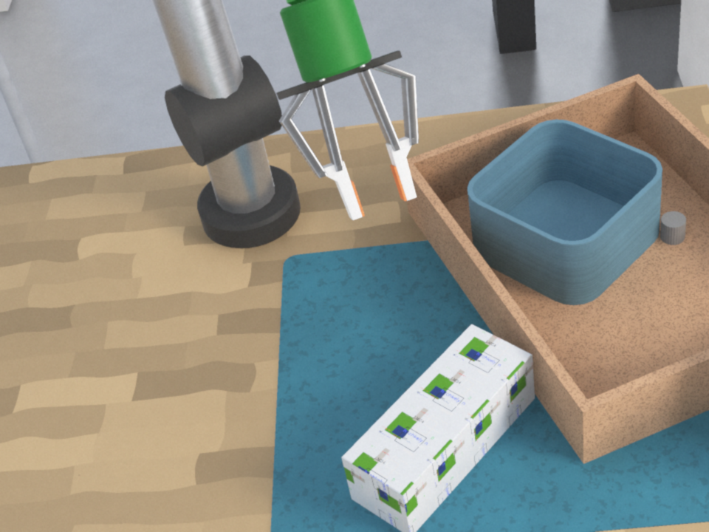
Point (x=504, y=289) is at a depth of 115.8 centimetres.
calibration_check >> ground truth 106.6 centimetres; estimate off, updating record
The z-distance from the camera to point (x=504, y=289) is 106.6 centimetres.
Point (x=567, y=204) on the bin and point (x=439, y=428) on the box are 35.3 centimetres apart.
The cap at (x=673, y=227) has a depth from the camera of 115.4 centimetres.
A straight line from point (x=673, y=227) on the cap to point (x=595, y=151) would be 11.1 centimetres long.
